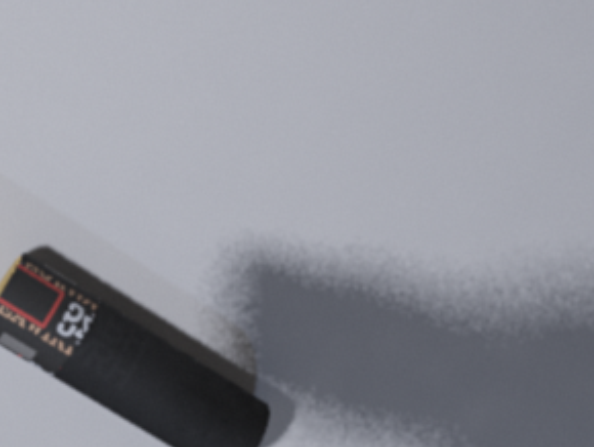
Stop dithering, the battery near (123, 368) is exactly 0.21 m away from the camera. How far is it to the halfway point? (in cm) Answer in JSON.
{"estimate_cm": 10.5}

